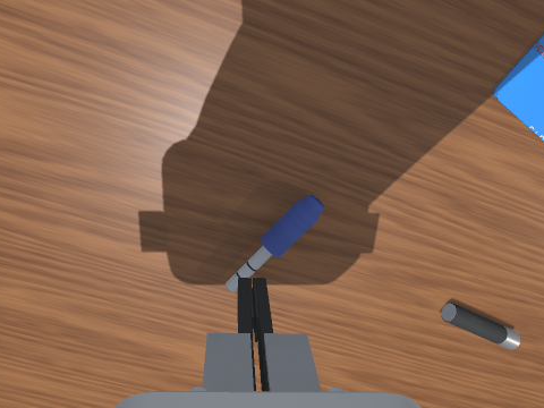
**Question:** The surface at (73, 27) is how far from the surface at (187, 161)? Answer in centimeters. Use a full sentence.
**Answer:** Going straight from the surface at (187, 161) to the surface at (73, 27) covers 6.9 cm.

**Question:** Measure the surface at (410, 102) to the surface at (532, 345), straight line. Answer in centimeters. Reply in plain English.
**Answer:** Straight-line distance, the surface at (410, 102) to the surface at (532, 345): 16.4 cm.

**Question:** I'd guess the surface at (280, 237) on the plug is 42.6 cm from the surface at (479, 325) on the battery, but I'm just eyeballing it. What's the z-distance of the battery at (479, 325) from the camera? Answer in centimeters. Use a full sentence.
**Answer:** The battery at (479, 325) has a depth from the camera of 21.5 cm.

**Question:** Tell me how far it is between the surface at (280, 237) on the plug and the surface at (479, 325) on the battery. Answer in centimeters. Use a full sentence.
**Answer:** The Euclidean distance from the surface at (280, 237) on the plug to the surface at (479, 325) on the battery measures 12 cm.

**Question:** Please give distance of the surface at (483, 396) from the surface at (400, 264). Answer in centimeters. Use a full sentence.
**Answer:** The surface at (483, 396) and the surface at (400, 264) are 11.4 cm apart.

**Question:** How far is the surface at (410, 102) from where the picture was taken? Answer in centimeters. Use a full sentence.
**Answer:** The camera sees the surface at (410, 102) at a depth of 17.6 cm.

